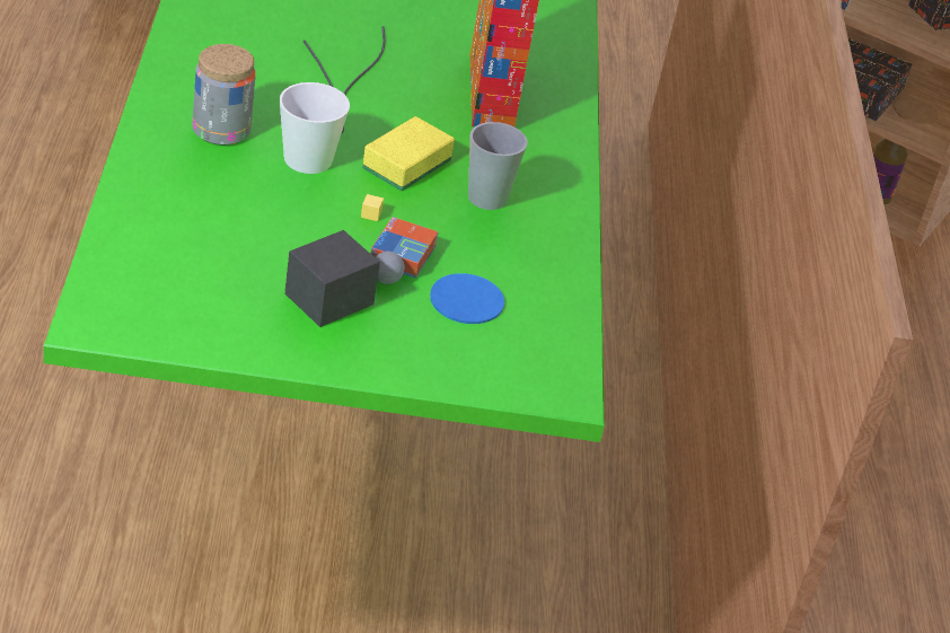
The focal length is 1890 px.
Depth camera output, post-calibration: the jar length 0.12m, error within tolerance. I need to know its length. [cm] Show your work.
Real size: about 12.0 cm (as stated)
There's nothing to calculate: the length is 12.0 cm.
